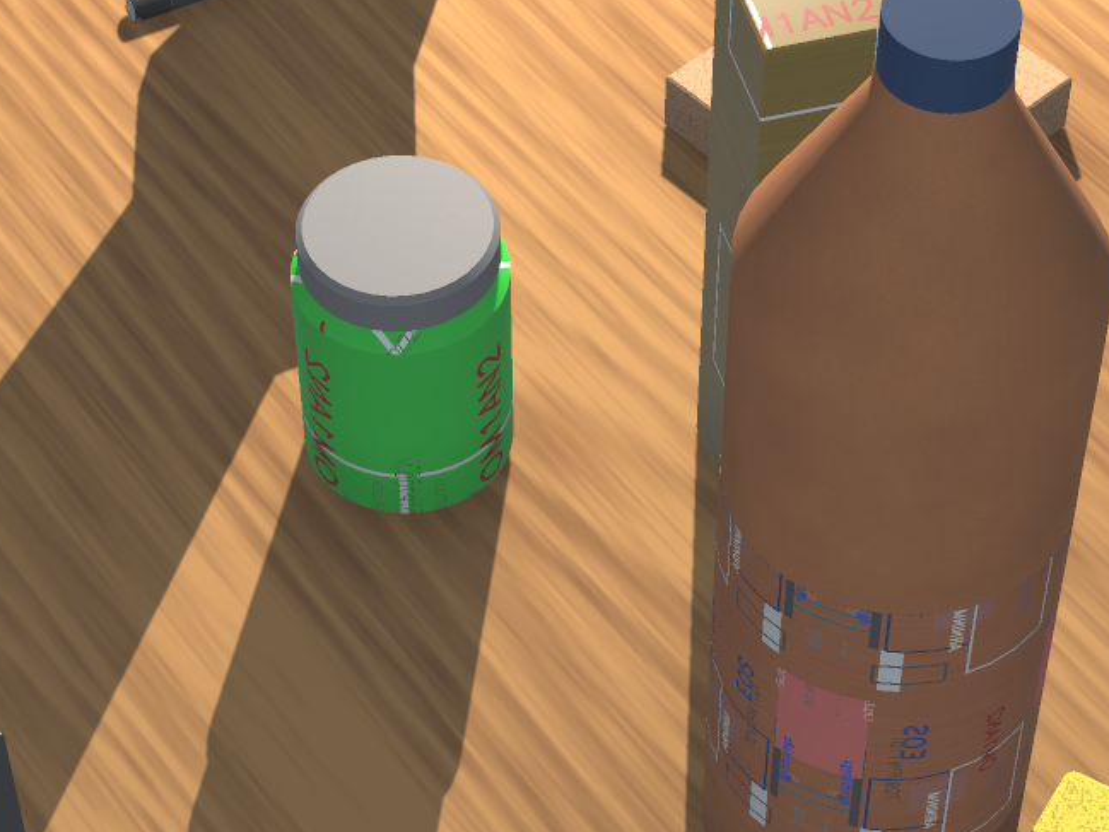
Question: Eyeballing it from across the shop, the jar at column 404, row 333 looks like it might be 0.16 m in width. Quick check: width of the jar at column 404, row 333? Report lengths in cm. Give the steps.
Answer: Distance from the camera ≈ 97.9 cm
Edge pixels: (295, 336), (509, 331)
Span in the image = √((509 − 295)² + (336 − 331)²) = 214 px
Focal length ≈ 3370 px
Physical span = distance from the camera × span in the image / focal length = 97.9 × 214 / 3370 = 6.2 cm
